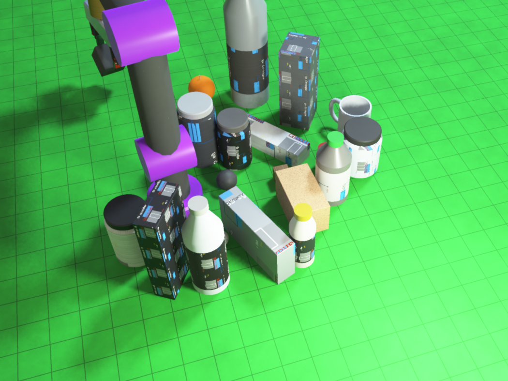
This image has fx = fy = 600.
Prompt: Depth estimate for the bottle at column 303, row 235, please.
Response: ~101.4 cm

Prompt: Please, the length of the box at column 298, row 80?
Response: ~20.5 cm

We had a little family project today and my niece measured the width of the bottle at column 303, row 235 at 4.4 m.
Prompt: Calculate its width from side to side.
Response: It looks closer to 4.4 cm, so I'd double-check that 4.4 m.

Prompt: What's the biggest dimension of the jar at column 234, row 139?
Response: ~12.8 cm

